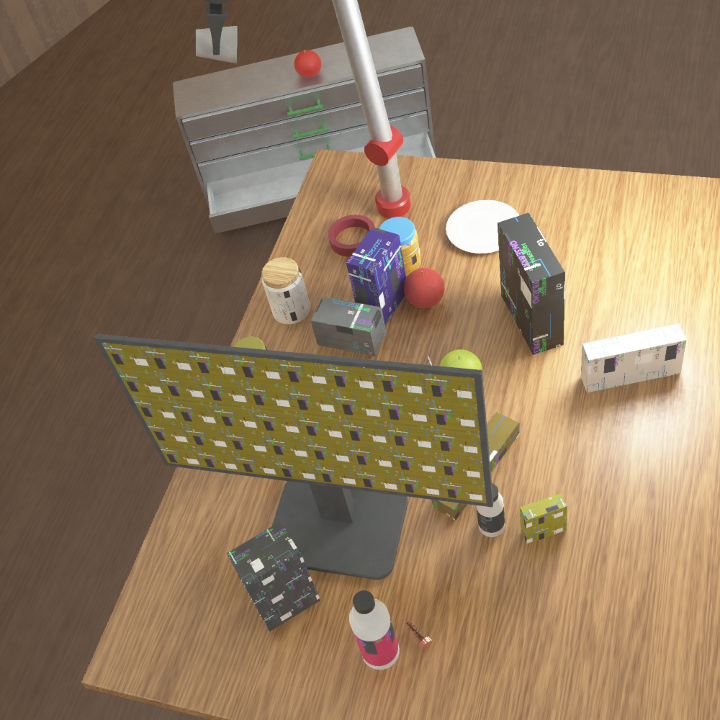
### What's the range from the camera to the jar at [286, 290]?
6.2ft

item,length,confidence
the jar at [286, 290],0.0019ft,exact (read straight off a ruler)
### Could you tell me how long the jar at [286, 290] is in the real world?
Roughly 0.4ft. The 0.0019ft figure must have the wrong number or unit.

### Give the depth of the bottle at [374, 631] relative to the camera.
4.7ft

